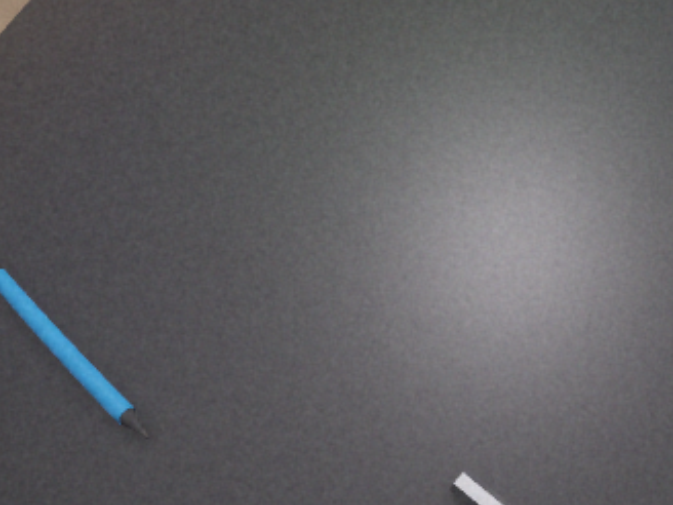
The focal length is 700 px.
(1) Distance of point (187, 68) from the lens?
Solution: 0.341 metres
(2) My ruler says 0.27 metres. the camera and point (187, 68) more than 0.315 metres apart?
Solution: No
